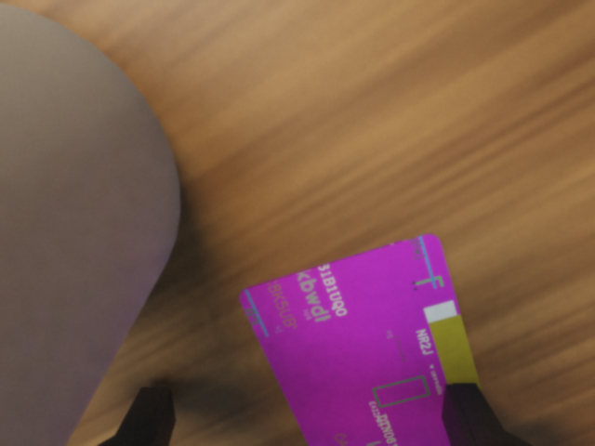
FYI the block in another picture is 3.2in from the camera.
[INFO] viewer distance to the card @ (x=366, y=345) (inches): 5.5
